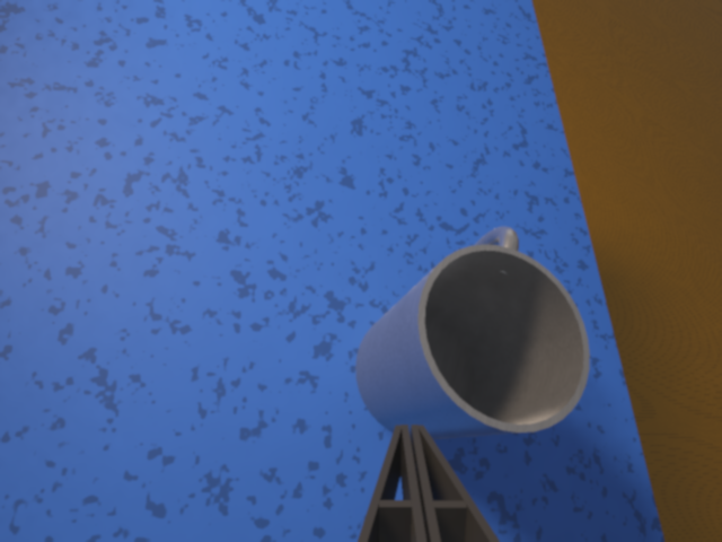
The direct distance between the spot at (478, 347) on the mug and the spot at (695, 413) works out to 1313 mm.
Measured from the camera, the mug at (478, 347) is 273 mm away.
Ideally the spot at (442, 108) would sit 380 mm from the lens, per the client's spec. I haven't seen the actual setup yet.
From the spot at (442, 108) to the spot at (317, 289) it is 203 mm.
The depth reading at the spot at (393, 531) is 81 mm.
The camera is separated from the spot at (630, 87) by 1726 mm.
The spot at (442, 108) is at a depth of 372 mm.
